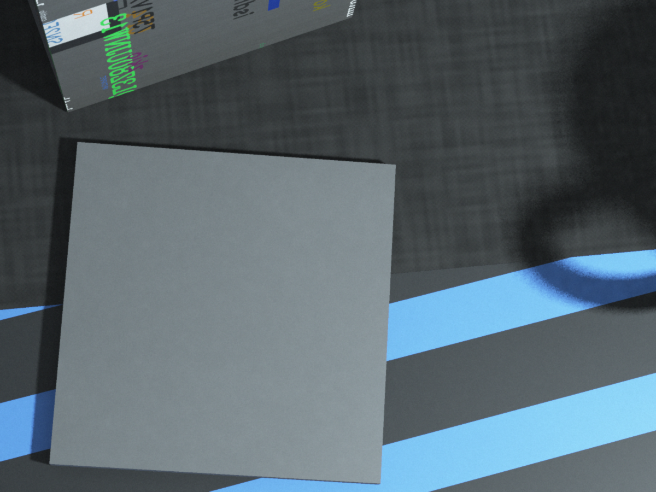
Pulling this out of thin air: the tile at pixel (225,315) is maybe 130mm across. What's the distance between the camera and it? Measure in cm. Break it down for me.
True span ≈ 9.8 cm
Opposite edges: (63, 303), (387, 323)
Apparent span = √((387 − 63)² + (323 − 303)²) = 325 px
Focal length ≈ 1670 px
Distance from the camera = focal length × true span / apparent span = 1670 × 9.8 / 325 = 50.4 cm
